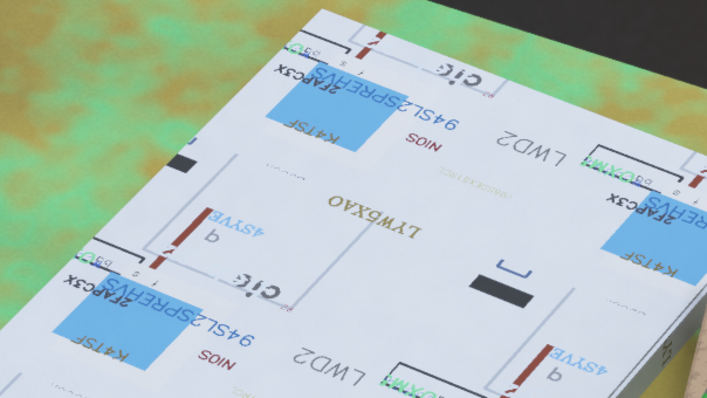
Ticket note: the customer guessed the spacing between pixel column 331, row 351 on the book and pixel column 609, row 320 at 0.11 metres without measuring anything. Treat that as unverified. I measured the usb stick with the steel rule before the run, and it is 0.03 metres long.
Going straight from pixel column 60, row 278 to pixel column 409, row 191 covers 0.09 metres.
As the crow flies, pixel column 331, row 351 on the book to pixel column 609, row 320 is 0.06 metres.
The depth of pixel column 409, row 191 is 1.34 metres.
